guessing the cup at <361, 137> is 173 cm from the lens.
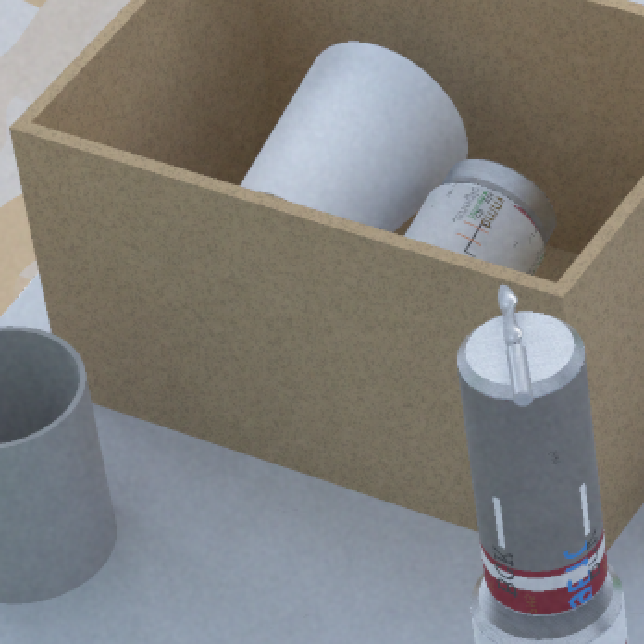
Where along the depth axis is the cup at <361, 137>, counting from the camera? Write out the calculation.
Real size ~ 8.1 cm
Endpoints: (291, 103), (434, 188)
Apparent size = sqrt((434 - 291)**2 + (188 - 103)**2) = 166 px
Focal length ~ 4790 px
Depth = focal length * real size / apparent size = 4790 * 8.1 / 166 = 233.7 cm
